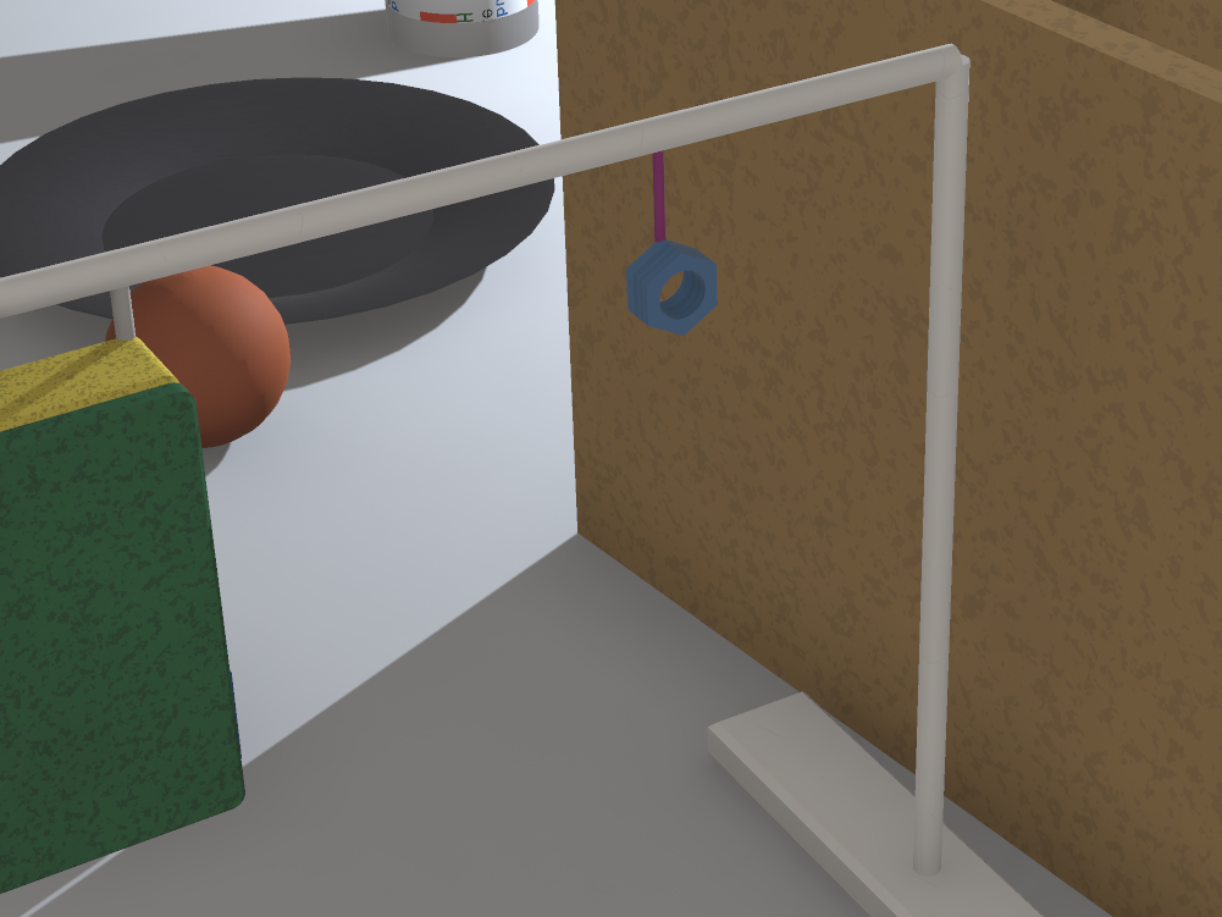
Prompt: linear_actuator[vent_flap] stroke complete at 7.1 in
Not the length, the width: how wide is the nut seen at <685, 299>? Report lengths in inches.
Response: 0.7 in

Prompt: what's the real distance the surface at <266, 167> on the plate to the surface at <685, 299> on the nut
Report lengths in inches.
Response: 20.5 in

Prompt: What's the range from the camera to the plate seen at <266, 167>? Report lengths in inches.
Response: 41.6 in

